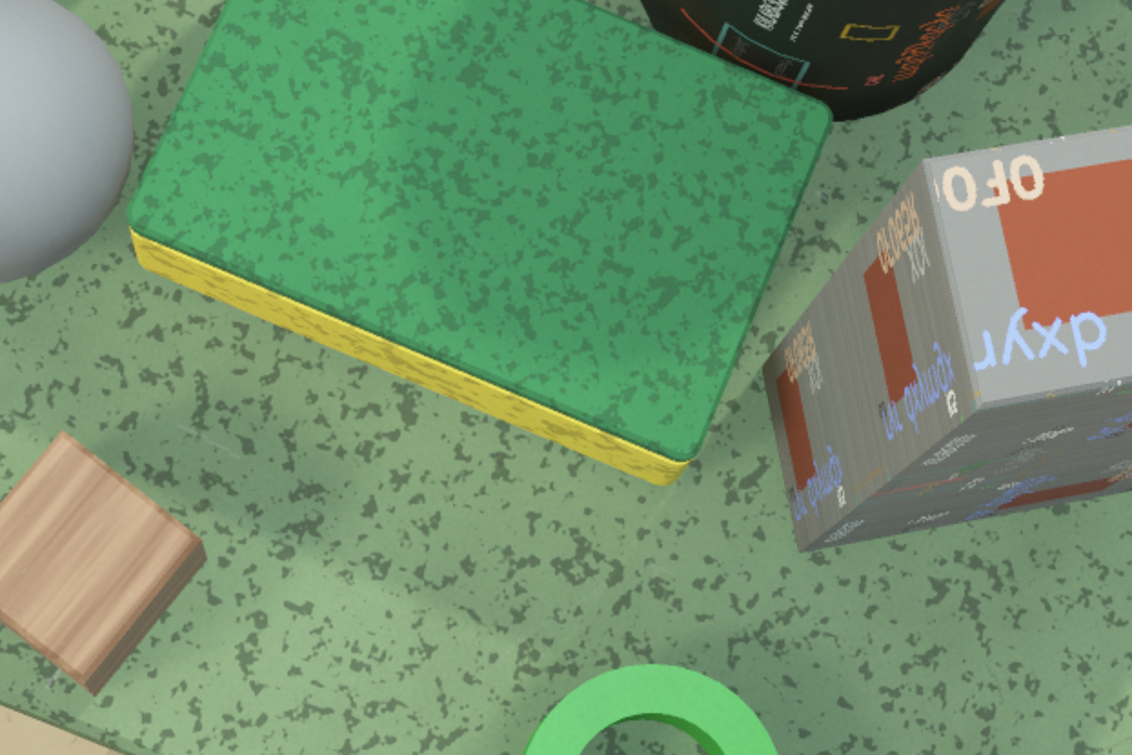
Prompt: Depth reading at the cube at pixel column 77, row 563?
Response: ~54.4 cm

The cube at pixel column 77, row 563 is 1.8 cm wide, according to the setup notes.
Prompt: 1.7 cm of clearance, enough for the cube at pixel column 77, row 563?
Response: no

